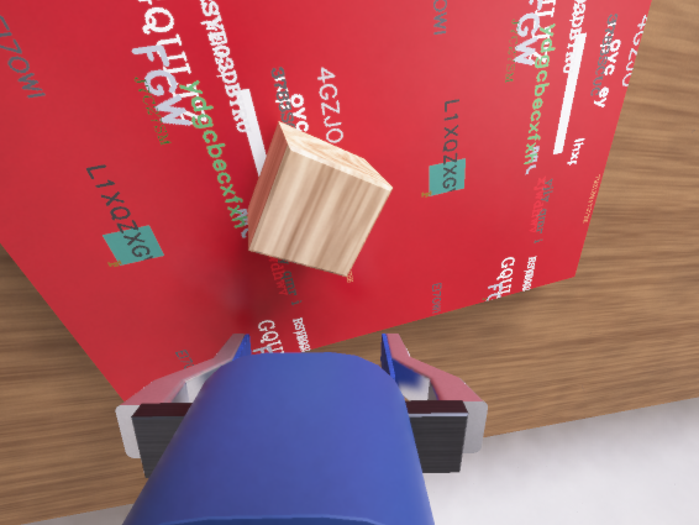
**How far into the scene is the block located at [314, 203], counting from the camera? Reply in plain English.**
The depth of the block located at [314, 203] is 9.2 centimeters.

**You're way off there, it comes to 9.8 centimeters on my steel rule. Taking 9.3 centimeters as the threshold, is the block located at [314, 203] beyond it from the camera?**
yes

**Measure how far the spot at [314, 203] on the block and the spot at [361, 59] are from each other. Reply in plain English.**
Taking depth into account, the spot at [314, 203] on the block and the spot at [361, 59] are 5 centimeters apart.

